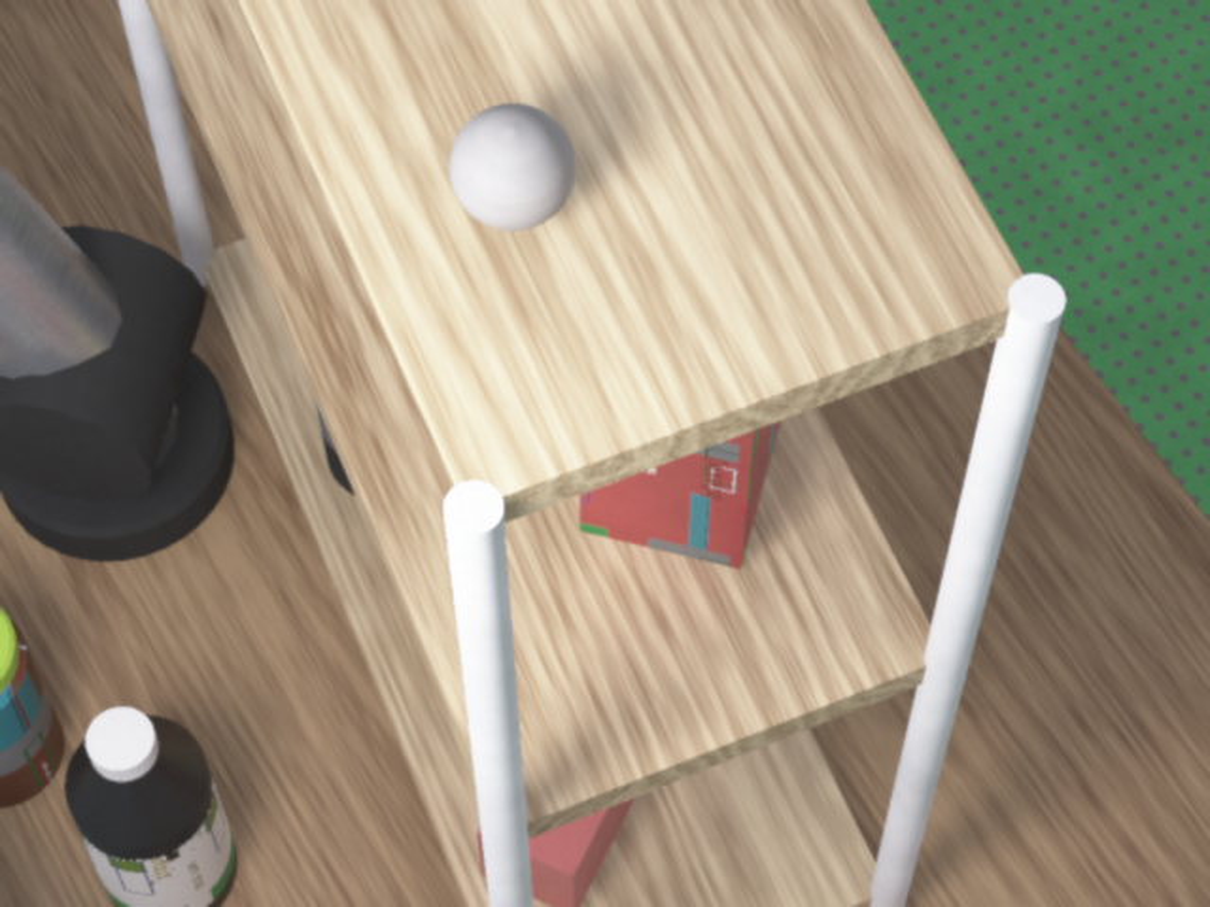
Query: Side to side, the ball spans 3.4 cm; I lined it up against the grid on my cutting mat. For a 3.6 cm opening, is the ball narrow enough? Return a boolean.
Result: true
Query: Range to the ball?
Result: about 77.2 cm
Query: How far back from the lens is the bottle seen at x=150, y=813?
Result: about 112.9 cm
